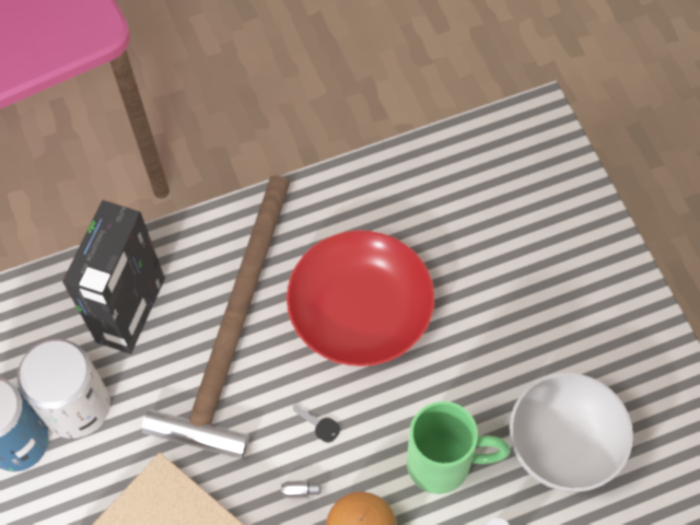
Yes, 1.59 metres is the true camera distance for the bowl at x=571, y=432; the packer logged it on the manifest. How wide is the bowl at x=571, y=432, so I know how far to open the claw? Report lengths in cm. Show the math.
Distance from the camera = 159.0 cm (your figure)
Endpoints: (515, 404), (625, 460)
Size in pixels = √((625 - 515)² + (460 - 404)²) = 123 px
Focal length ≈ 1240 px
True size = distance from the camera × size in pixels / focal length = 159.0 × 123 / 1240 = 15.8 cm
